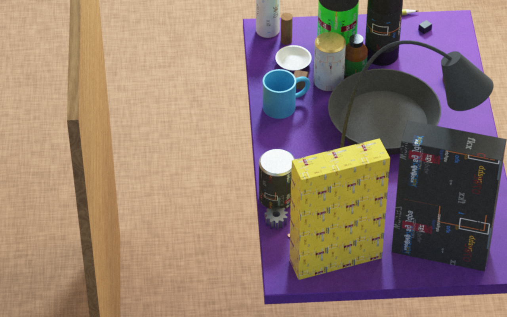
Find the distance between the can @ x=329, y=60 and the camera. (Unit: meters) 3.63 m.
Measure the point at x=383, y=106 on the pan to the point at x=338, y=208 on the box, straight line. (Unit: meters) 0.5 m.
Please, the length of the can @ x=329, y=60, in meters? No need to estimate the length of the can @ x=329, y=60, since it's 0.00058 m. That 0.00058 m doesn't fit this picture. I'd estimate 0.13 m.
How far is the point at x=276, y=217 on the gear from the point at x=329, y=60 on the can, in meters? 0.41 m.
